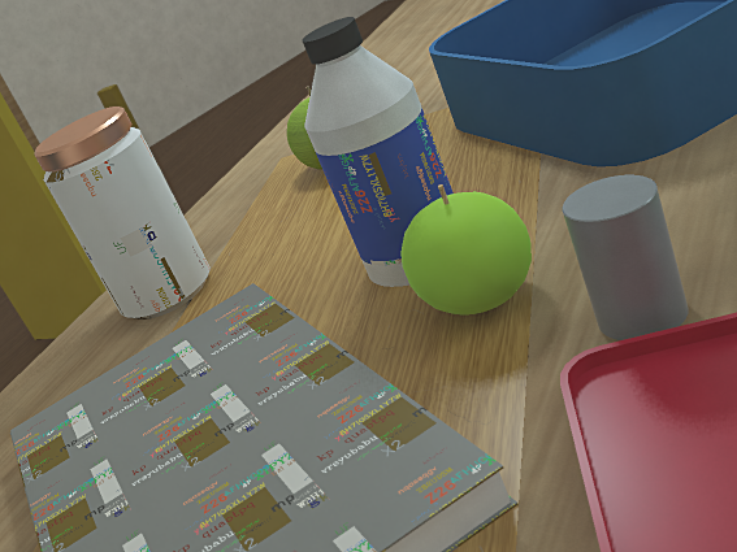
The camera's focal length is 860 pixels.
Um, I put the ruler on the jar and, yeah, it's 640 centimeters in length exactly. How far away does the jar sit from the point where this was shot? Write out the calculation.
640 centimeters can't be right, so I'll go by the picture.
Real size ≈ 14.2 cm
Opposite edges: (74, 123), (173, 309)
Size in the image = sqrt((173 - 74)^2 + (309 - 123)^2) = 211 px
Depth = focal length * real size / size in the image = 860 * 14.2 / 211 = 57.9 cm
